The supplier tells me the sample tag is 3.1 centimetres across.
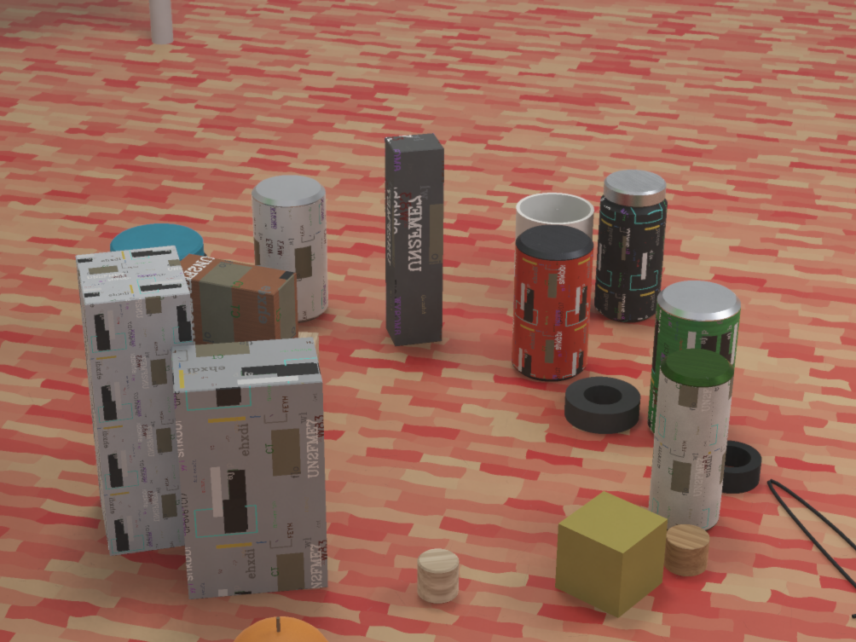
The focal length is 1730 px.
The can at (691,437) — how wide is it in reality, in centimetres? 5.2 centimetres.
